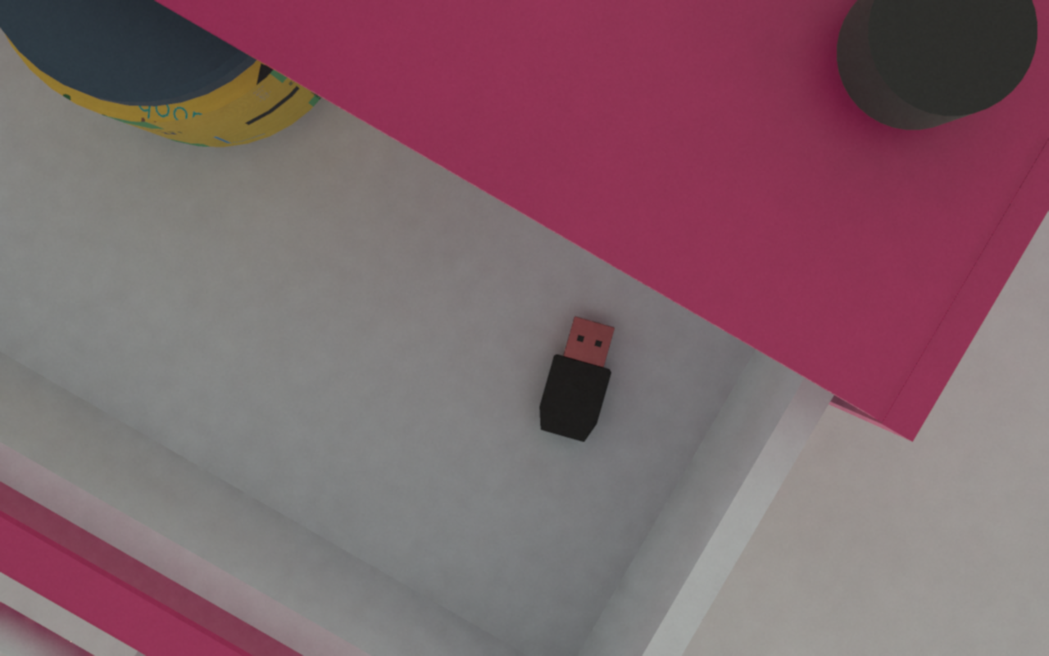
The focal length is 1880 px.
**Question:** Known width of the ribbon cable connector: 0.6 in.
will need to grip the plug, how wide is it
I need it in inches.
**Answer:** Around 0.7 in, I'd say.

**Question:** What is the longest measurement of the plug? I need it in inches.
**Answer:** My estimate is 1.3 in.

